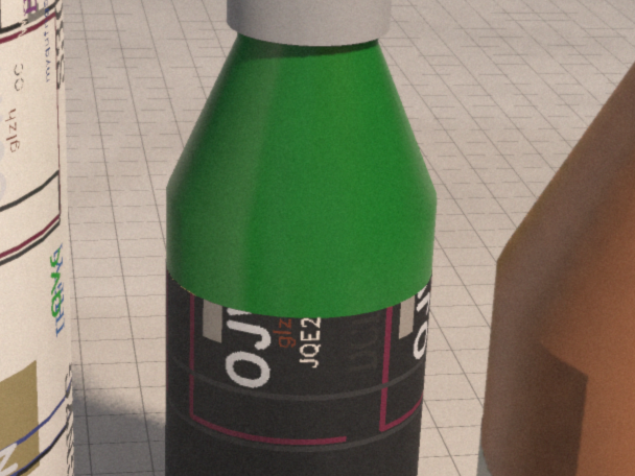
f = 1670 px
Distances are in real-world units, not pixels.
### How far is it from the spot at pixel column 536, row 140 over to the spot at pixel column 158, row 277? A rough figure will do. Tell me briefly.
Just about 8 in.

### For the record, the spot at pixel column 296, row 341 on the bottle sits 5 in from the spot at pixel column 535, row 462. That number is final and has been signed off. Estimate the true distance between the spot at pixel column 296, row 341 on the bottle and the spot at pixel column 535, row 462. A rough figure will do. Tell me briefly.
No need to estimate: it's 5 in.

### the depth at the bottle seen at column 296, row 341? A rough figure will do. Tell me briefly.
It's 12 in away.

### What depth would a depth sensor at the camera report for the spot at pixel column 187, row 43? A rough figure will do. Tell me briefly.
Depth: 30 in.

